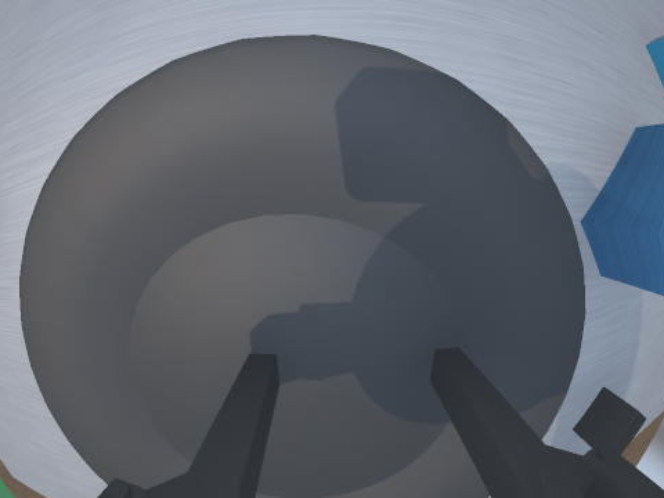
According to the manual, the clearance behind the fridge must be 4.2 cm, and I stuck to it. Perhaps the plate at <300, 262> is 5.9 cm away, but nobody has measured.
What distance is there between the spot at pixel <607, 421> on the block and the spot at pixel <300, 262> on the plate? 19.6 cm
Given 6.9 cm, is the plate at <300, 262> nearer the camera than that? No
